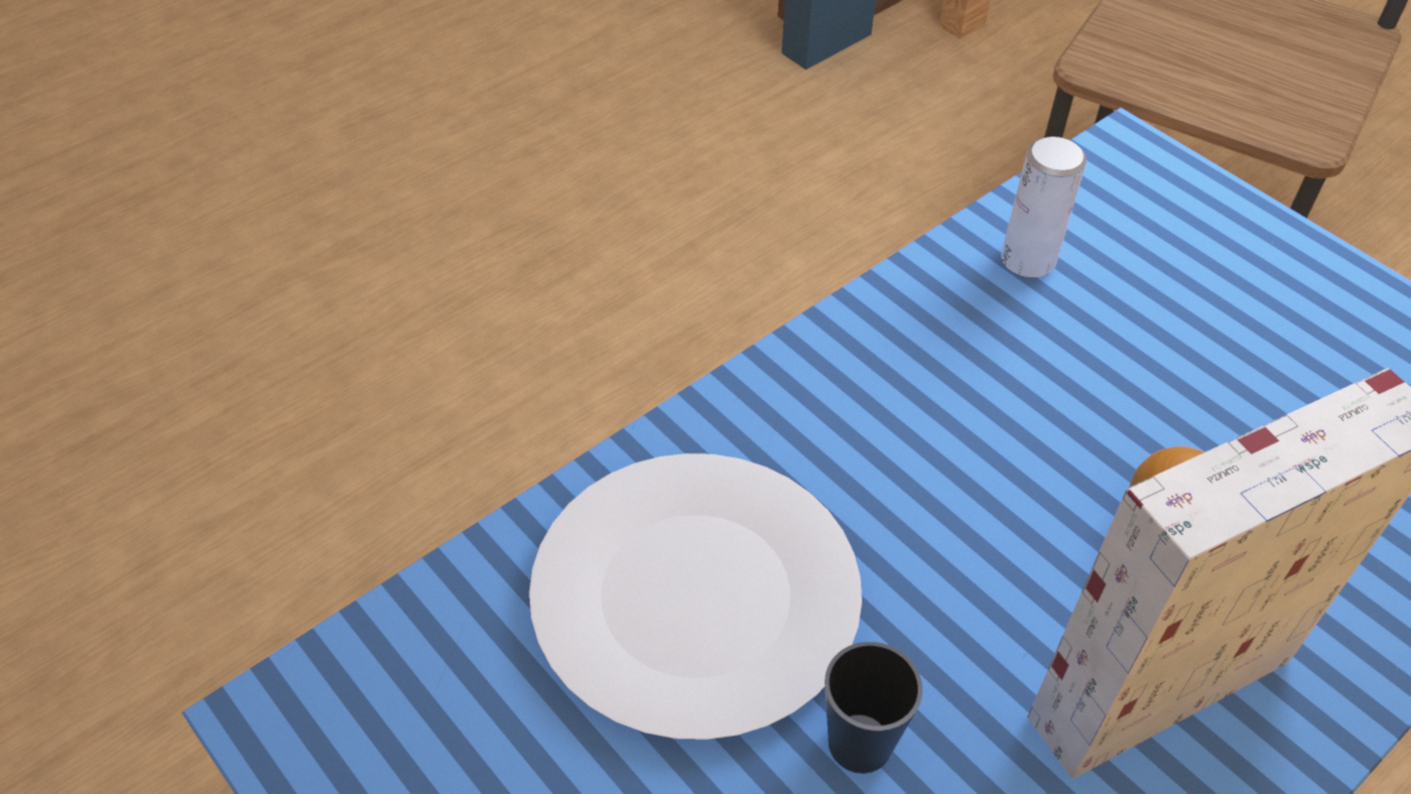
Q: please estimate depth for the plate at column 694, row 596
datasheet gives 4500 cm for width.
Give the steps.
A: 4500 cm can't be right, so I'll go by the picture.
Actual span ≈ 25.5 cm
Opposite edges: (530, 590), (861, 601)
Span in pixels = √((861 - 530)² + (601 - 590)²) = 331 px
Focal length ≈ 1320 px
Distance from the camera = focal length · actual span / span in pixels = 1320 · 25.5 / 331 = 101.7 cm
